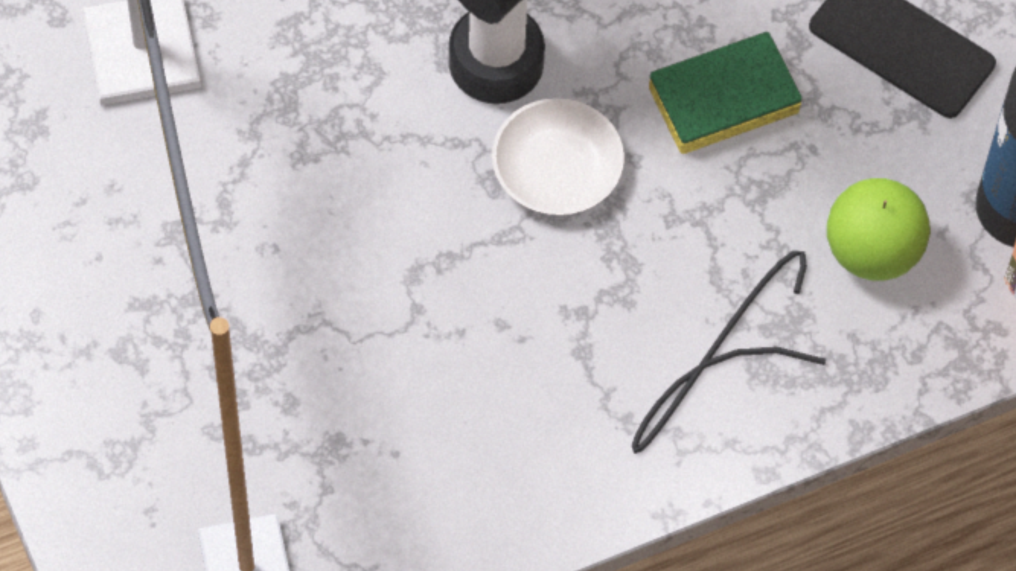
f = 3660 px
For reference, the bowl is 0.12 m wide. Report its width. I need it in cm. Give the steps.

Physical size: about 12.0 cm (your figure)
So the width is 12.0 cm.
